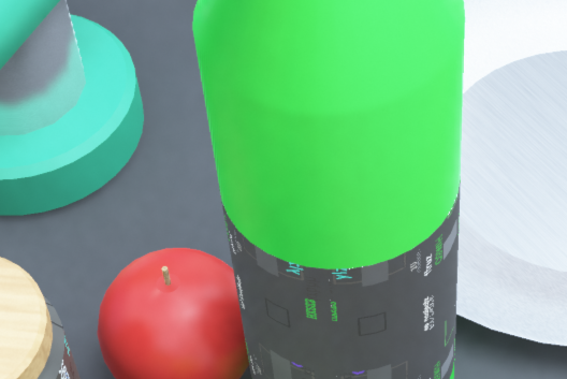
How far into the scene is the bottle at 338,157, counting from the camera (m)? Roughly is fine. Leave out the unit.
0.46
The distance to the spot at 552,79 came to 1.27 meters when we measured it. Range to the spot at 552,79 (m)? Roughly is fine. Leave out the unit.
1.27
